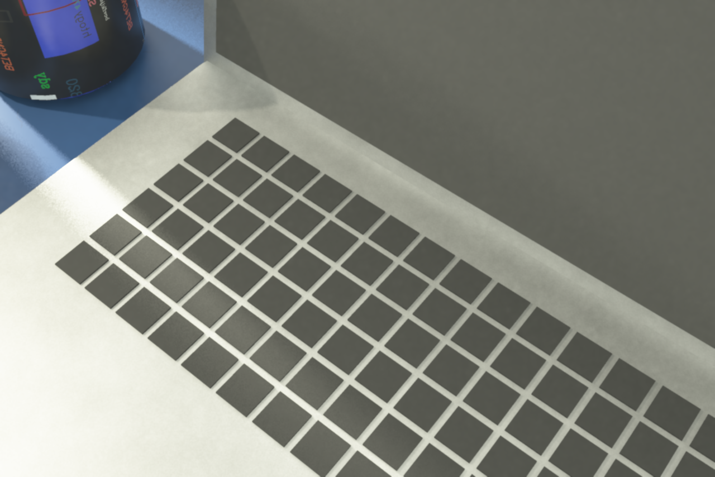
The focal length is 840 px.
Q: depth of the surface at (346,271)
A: 14.1 inches
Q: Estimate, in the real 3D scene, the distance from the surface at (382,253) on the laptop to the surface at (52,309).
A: 5.5 inches
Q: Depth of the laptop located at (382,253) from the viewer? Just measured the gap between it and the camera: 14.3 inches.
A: 14.3 inches
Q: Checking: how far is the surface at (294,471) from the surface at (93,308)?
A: 4.3 inches
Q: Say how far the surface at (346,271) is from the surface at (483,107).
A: 3.5 inches
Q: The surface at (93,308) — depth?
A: 13.6 inches
